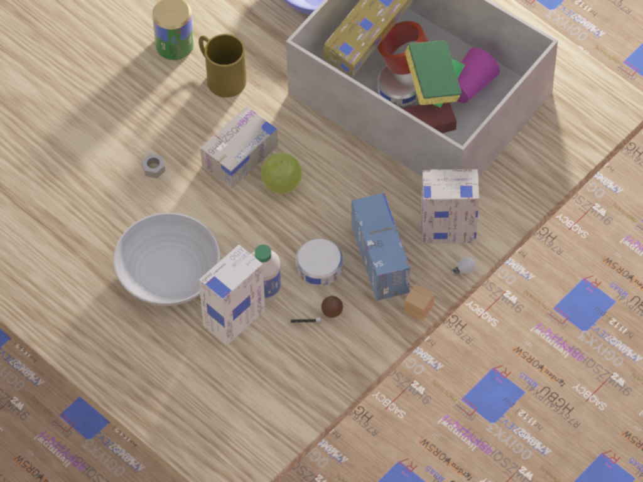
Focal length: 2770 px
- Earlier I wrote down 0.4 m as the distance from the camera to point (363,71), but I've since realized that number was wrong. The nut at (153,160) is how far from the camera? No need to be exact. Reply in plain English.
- Maybe 5.2 m.
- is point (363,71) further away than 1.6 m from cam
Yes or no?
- yes
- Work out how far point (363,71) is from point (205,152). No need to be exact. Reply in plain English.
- About 0.4 m.
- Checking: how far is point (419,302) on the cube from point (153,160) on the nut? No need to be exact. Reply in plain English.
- Approximately 0.6 m.
